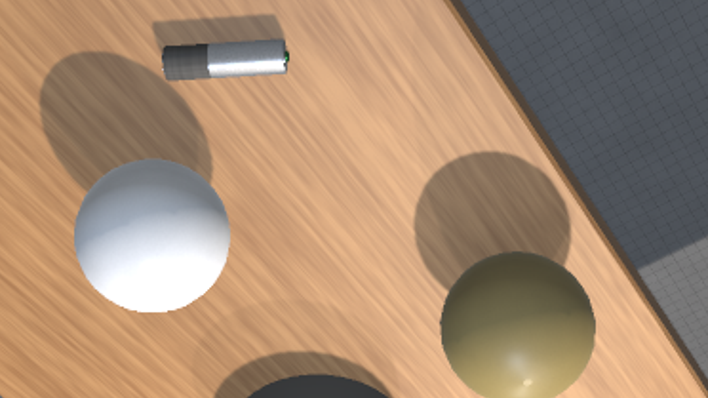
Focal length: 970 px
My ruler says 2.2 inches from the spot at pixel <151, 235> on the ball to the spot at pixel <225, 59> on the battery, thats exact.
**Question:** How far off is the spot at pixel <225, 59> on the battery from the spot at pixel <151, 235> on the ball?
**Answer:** 2.2 inches

